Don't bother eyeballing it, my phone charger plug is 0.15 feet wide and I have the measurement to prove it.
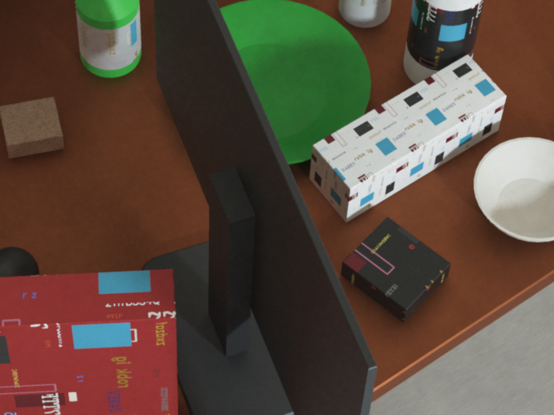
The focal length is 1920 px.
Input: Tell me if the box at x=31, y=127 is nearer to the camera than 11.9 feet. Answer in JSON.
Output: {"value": true}
